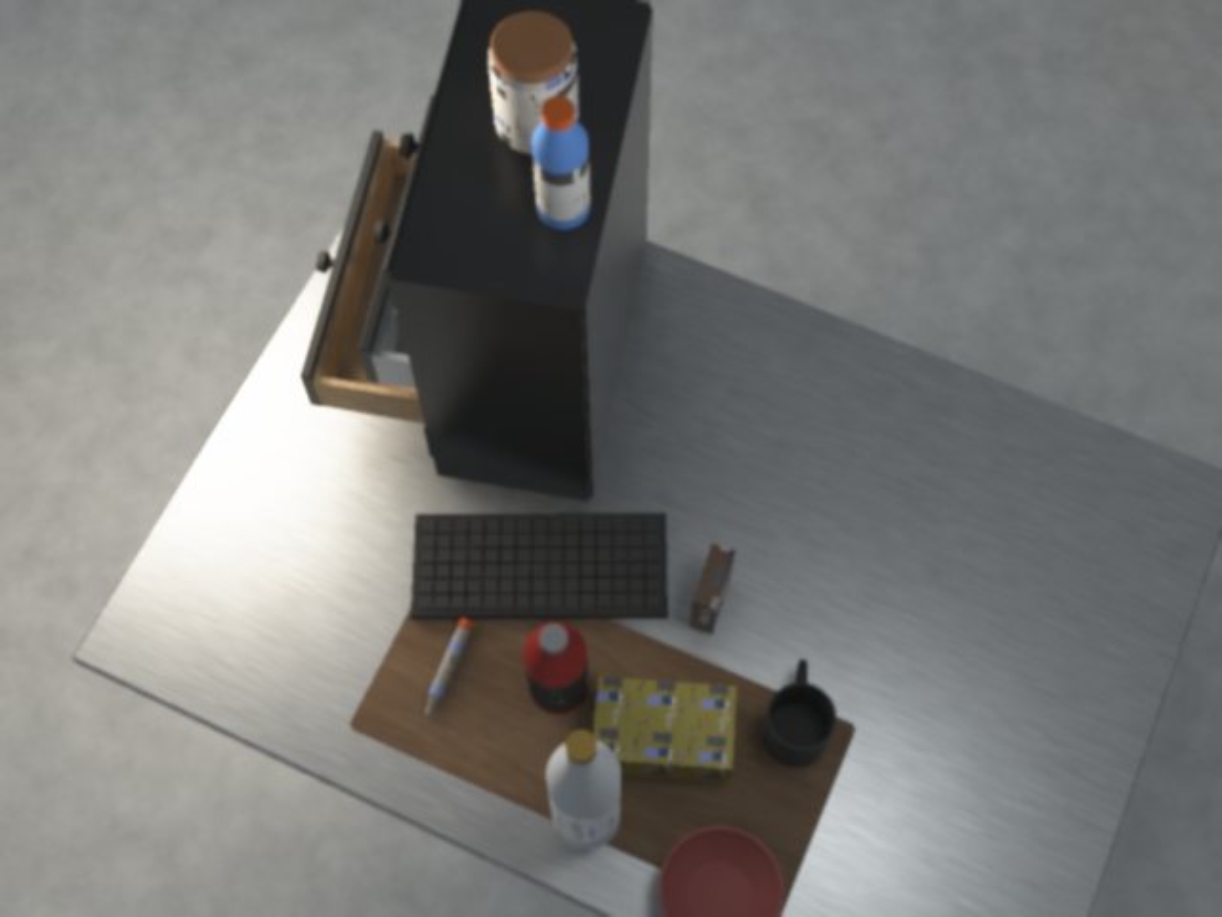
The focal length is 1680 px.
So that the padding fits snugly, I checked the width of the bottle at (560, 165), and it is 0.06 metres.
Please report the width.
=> Width-wise, the bottle at (560, 165) comes in at 0.06 metres.
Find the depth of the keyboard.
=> The distance from the camera to the keyboard is 2.4 metres.
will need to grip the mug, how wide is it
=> The mug has a width of 0.1 metres.
